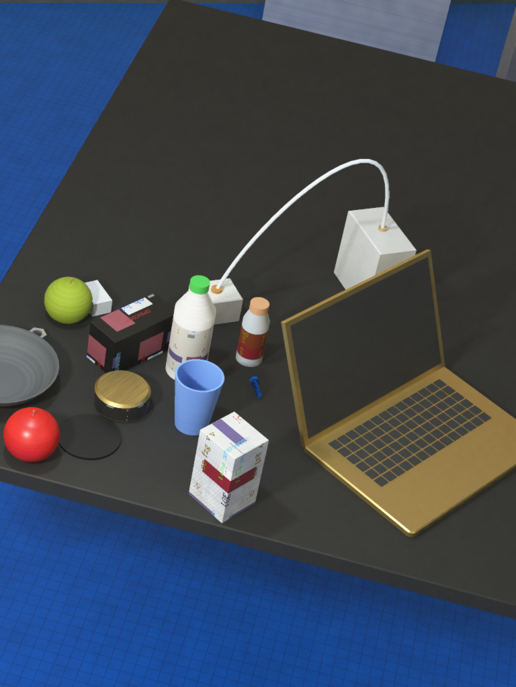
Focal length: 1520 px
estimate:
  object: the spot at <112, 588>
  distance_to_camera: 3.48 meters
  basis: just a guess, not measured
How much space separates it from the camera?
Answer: 3.13 meters
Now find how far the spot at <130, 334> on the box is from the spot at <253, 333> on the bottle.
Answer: 0.2 meters
